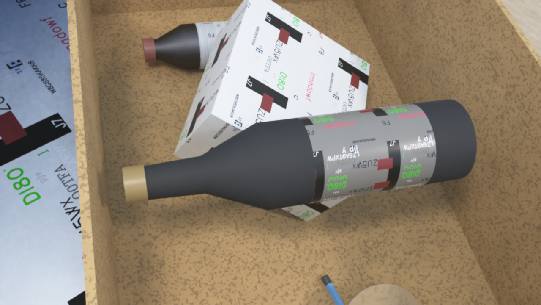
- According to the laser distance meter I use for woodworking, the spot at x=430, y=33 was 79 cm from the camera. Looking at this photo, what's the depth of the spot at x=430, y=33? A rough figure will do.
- 79 cm.
